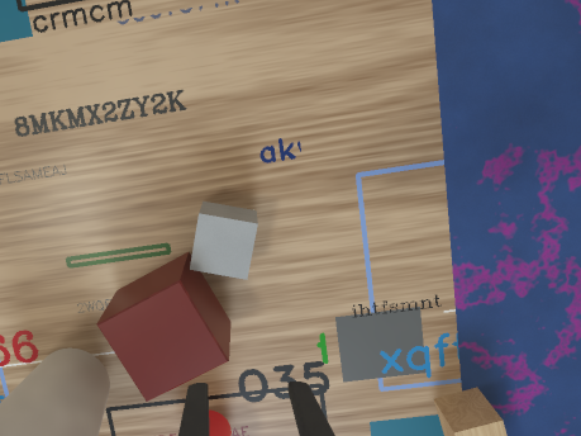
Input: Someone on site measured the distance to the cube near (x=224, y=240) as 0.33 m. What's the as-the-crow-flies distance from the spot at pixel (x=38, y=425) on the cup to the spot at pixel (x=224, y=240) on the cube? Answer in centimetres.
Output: I get 14.2 centimeters.
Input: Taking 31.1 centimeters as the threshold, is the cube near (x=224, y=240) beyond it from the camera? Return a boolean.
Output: True
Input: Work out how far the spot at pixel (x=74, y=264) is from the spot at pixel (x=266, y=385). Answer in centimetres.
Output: Straight line: 15.7 centimeters.
